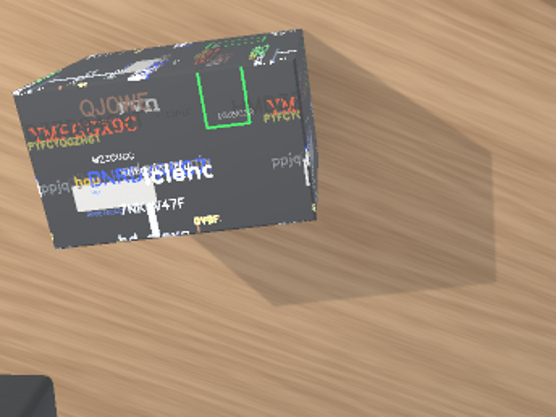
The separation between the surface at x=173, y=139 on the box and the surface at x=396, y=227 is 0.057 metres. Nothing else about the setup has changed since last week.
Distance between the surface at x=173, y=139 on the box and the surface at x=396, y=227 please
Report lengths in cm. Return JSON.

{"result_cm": 5.7}

